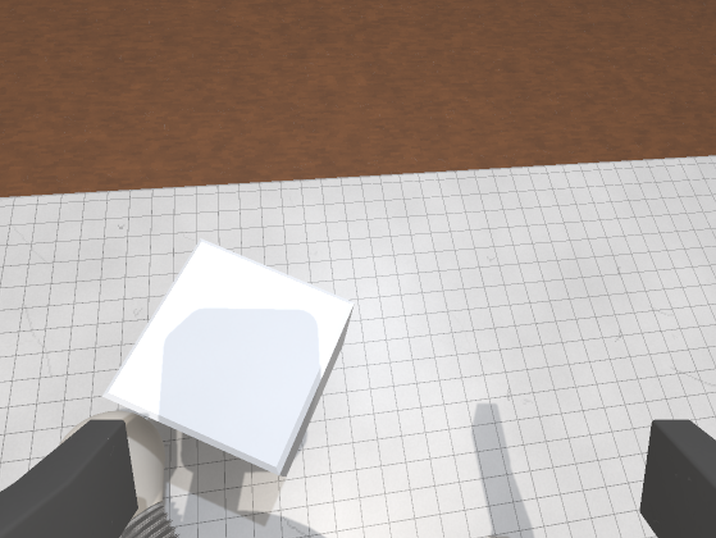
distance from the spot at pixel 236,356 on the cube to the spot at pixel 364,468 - 2.6 inches
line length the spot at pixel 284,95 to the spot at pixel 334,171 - 10.9 inches
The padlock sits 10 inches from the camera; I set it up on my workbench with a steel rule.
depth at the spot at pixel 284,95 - 52.8 inches
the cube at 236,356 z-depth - 5.1 inches
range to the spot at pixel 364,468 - 6.6 inches
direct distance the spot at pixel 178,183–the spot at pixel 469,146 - 30 inches
